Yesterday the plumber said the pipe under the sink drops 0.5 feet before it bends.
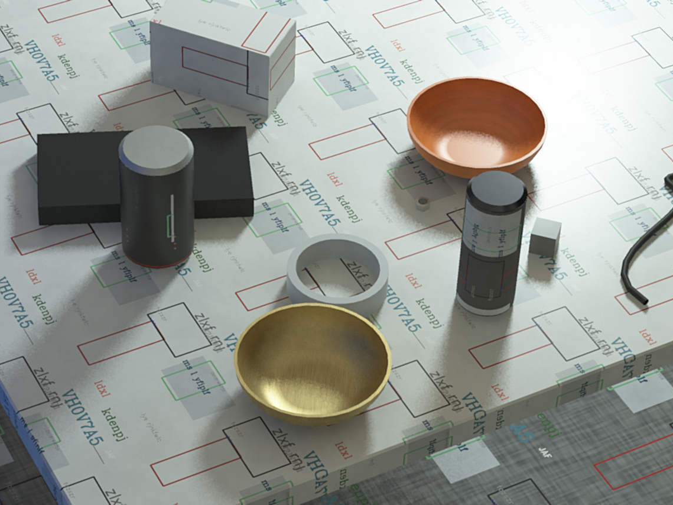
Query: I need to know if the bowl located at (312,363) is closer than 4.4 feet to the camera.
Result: No.
